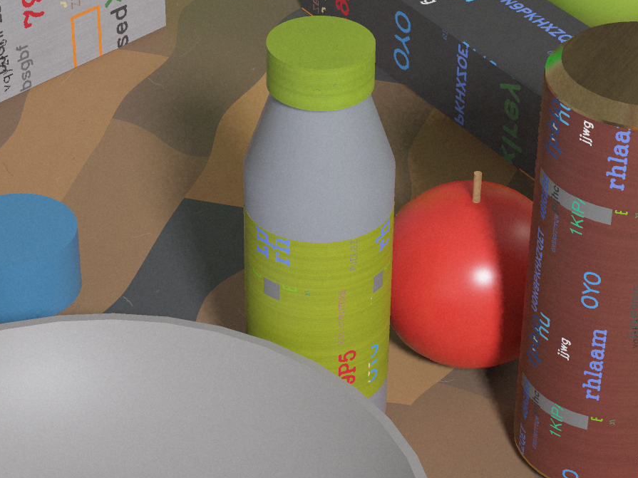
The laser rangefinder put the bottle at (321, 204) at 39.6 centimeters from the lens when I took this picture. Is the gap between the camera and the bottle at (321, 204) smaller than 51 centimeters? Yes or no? yes
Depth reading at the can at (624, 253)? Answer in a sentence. The camera is separated from the can at (624, 253) by 38.2 centimeters.
